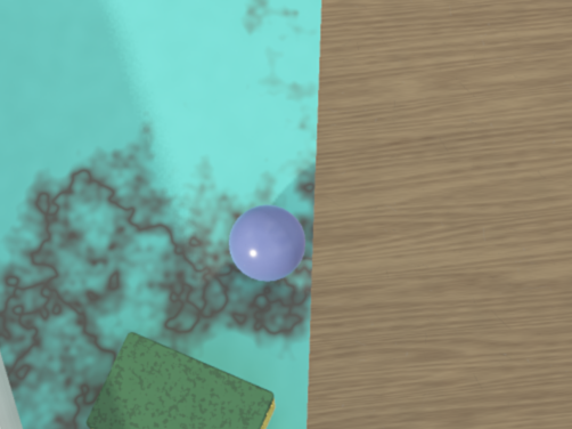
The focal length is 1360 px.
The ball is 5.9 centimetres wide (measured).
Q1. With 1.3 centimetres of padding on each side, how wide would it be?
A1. 8.5 centimetres

